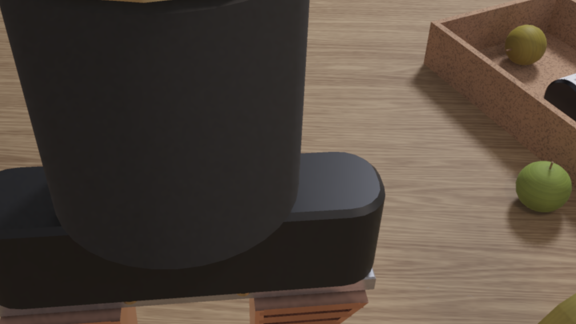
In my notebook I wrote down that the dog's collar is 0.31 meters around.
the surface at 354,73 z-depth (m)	1.002
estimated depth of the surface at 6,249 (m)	0.165
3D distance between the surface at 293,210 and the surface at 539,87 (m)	0.894
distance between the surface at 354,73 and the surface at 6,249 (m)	0.872
